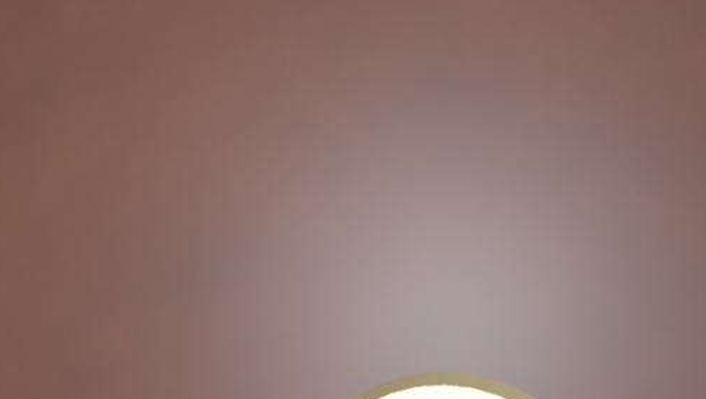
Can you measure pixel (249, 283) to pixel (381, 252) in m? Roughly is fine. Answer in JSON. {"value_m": 0.04}
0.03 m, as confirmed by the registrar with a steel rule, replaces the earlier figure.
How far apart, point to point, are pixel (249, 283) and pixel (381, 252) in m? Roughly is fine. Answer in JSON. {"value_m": 0.03}
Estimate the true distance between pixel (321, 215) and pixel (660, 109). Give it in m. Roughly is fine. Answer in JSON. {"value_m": 0.08}
